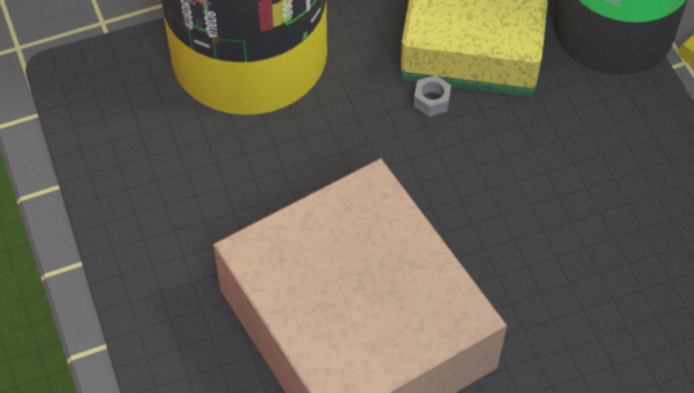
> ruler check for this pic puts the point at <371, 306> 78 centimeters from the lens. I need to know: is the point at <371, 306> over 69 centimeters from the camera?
Yes.
